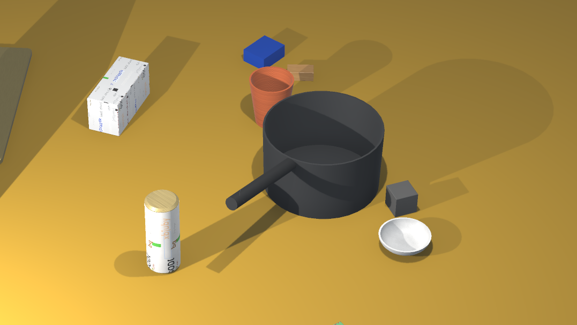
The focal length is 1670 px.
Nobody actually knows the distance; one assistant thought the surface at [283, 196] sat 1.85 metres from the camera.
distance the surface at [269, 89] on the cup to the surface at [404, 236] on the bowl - 0.41 metres
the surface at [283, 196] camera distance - 2.73 metres
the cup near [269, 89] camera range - 2.93 metres
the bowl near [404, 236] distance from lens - 2.69 metres
